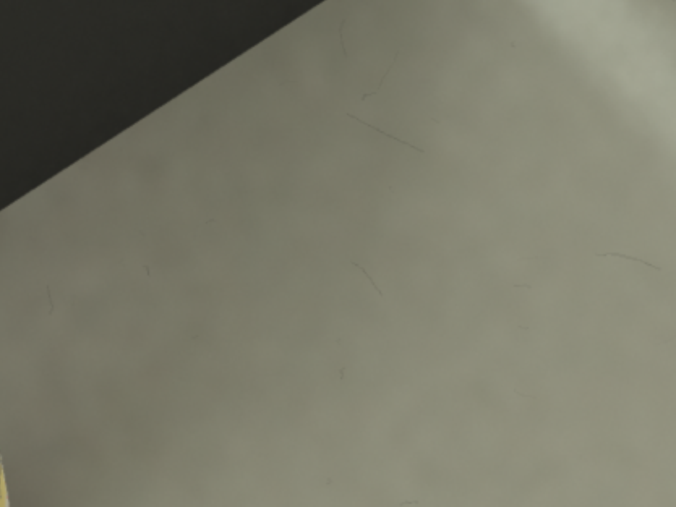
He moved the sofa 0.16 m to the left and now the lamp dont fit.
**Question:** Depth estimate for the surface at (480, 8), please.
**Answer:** 1.186 m

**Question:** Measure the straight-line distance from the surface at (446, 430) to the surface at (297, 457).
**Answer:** 0.055 m

